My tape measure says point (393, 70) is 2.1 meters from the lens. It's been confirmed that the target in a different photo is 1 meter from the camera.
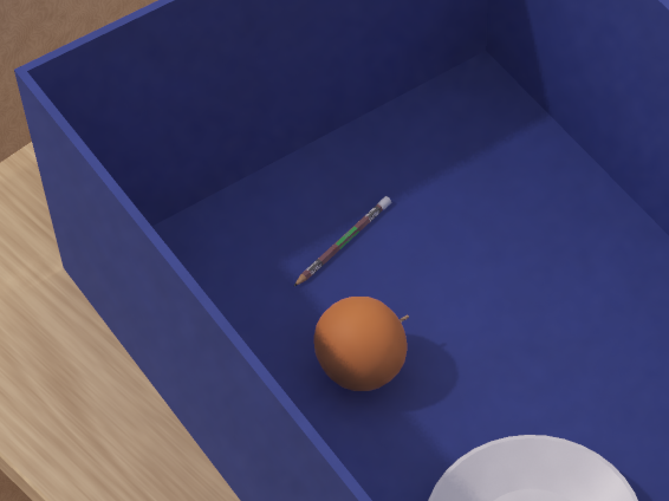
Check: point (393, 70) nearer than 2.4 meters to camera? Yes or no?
yes
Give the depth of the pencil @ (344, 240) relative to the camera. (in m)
2
